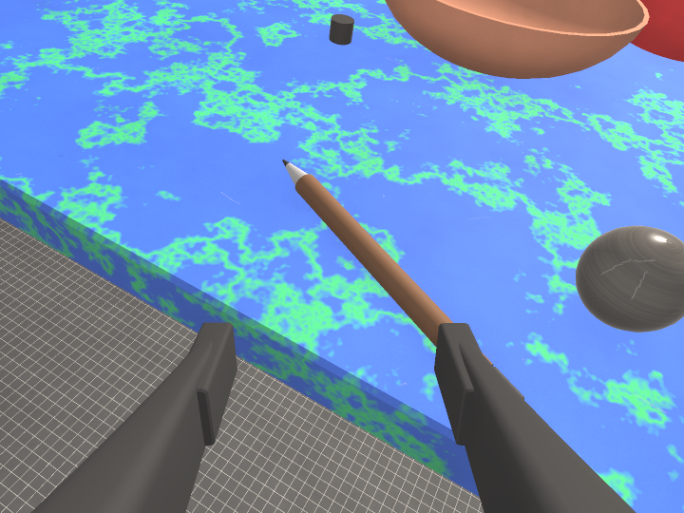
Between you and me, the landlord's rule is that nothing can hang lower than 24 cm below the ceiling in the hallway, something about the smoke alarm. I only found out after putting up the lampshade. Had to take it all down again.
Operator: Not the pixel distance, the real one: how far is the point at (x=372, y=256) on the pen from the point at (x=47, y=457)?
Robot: 81.7 cm
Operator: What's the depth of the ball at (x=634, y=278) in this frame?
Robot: 15.8 cm
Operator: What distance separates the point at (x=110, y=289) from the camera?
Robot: 98.1 cm
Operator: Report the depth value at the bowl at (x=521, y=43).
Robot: 26.1 cm
